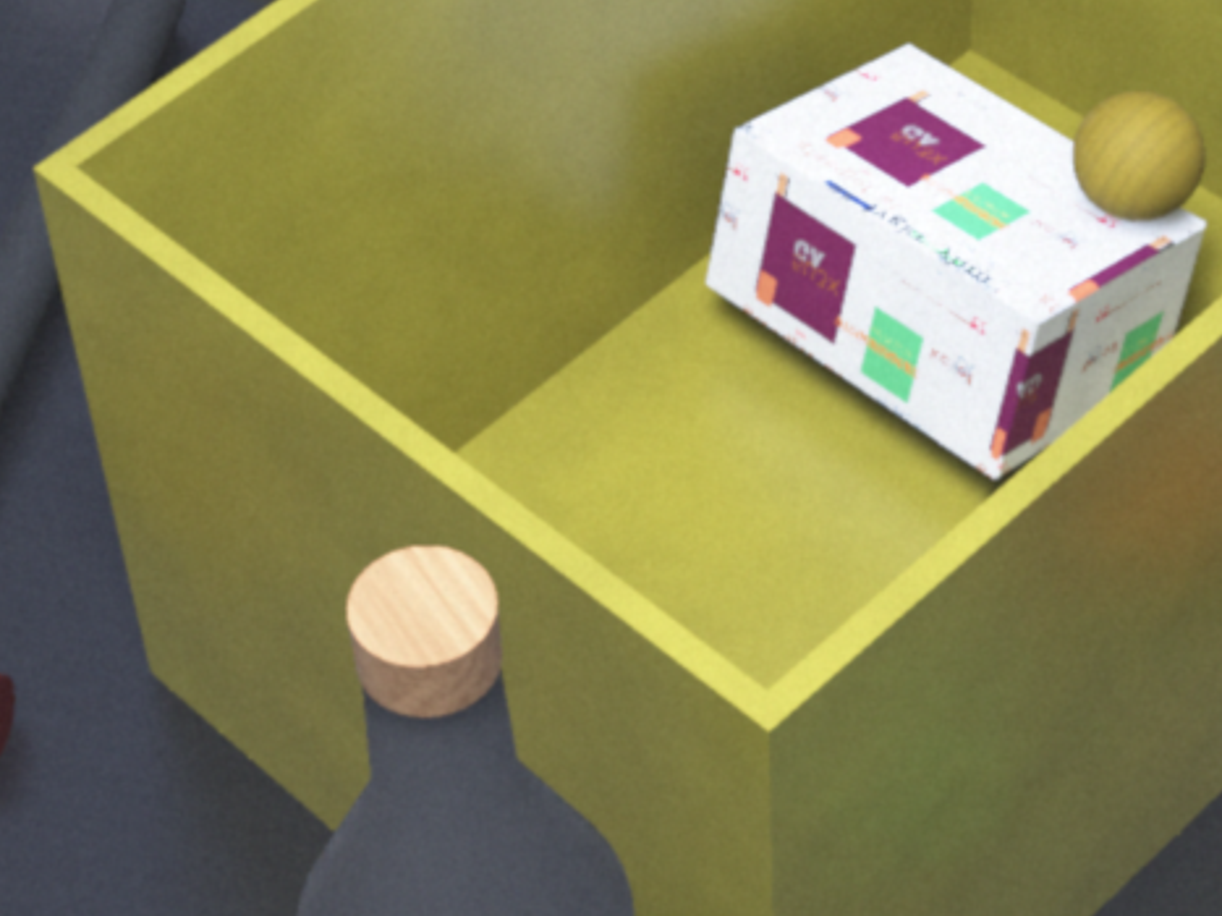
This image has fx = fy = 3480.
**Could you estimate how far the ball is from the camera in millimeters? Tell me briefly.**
Estimated at 1041mm.

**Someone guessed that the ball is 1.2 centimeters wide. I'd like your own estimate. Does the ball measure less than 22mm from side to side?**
No.

